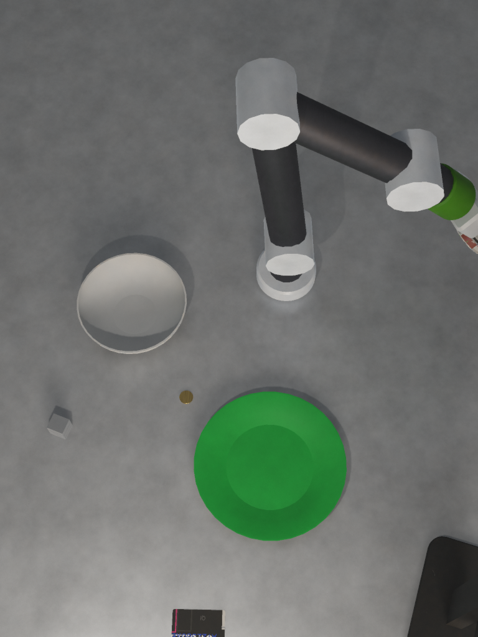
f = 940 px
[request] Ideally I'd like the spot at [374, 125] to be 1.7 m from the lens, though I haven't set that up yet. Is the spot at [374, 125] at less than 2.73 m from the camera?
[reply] yes
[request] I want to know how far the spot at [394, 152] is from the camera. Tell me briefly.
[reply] Along the camera's viewing axis, the spot at [394, 152] is 1.36 m out.
